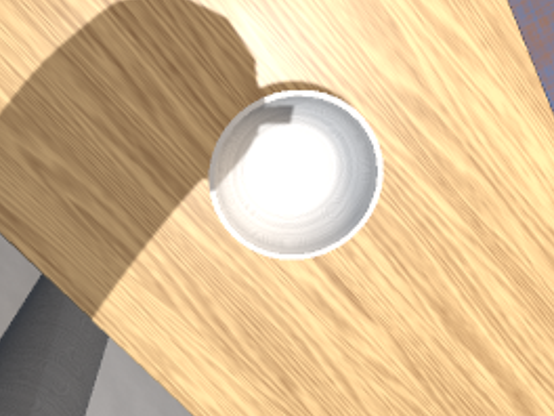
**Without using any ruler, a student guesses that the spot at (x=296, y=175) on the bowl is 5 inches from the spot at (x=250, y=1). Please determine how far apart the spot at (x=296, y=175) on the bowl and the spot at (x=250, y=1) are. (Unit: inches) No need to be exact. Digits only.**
4

